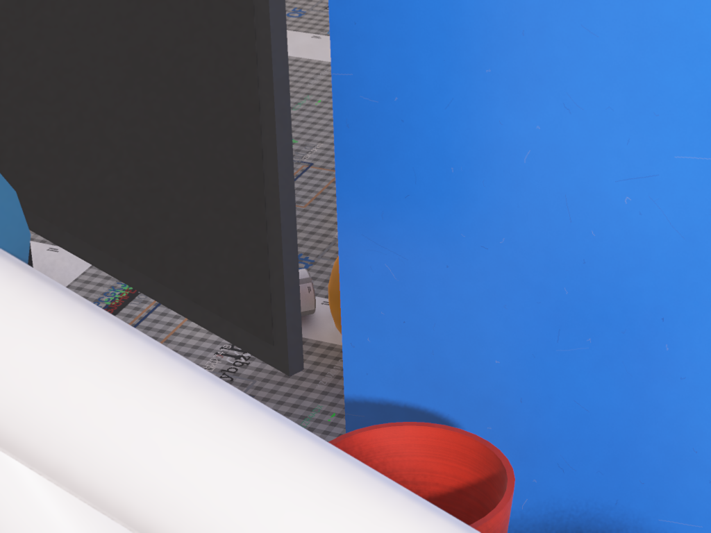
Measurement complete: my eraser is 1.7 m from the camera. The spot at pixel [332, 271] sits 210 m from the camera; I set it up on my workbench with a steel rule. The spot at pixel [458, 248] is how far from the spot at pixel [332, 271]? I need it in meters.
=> 0.23 m.
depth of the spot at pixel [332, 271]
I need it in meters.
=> That 210 m doesn't fit this picture. I'd estimate 1.11 m.
